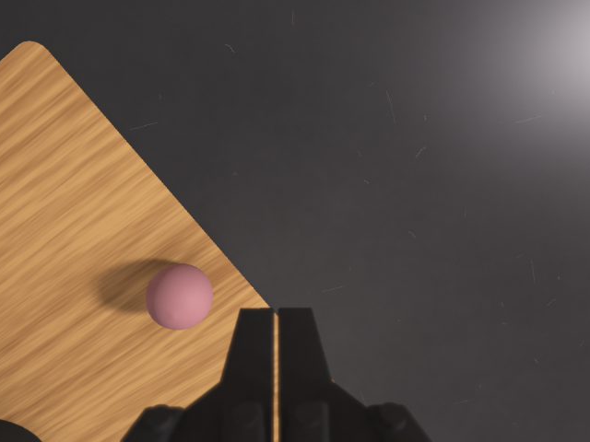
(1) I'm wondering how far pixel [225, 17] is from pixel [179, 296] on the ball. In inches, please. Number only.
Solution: 6.4
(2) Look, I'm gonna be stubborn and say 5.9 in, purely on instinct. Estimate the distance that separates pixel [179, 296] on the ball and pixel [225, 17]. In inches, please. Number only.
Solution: 6.4
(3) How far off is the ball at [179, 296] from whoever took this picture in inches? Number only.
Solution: 8.7
